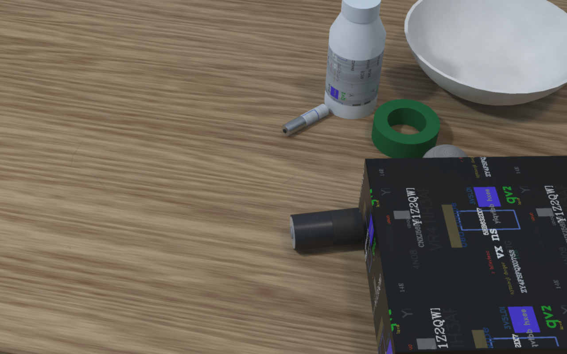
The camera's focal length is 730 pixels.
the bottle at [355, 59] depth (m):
0.578
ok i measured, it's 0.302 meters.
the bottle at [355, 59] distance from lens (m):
0.302
